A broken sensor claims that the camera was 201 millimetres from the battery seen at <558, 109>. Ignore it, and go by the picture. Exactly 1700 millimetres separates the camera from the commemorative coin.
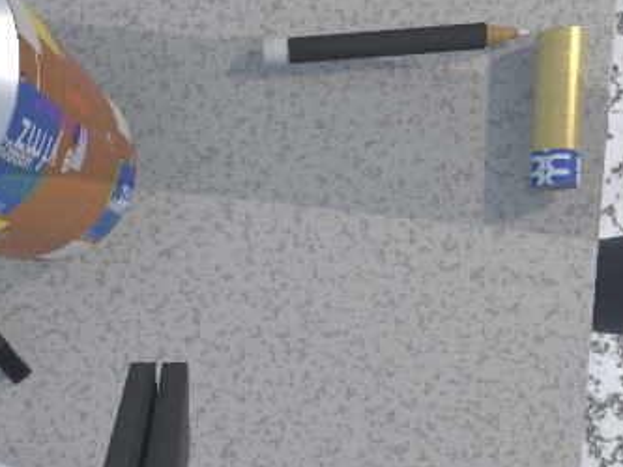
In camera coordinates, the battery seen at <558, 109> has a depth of 251 millimetres.
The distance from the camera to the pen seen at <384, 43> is 257 millimetres.
